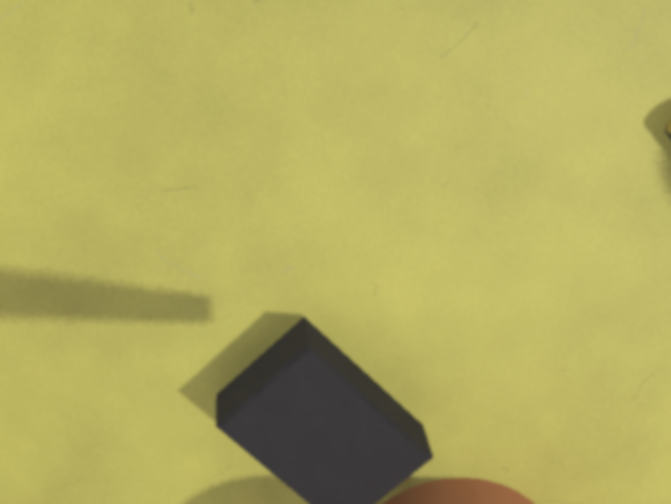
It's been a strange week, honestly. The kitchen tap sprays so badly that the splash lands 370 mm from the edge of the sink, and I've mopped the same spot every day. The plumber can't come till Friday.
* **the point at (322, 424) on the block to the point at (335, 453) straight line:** 9 mm
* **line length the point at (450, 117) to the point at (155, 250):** 75 mm
